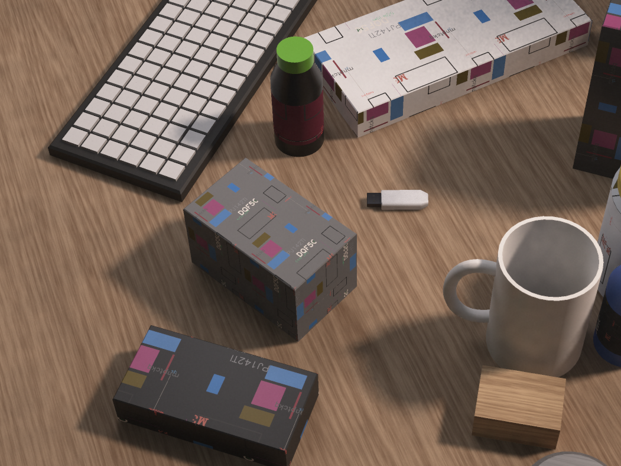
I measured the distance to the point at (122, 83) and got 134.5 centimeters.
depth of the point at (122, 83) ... 134.5 centimeters
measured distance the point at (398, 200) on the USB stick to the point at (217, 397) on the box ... 28.5 centimeters
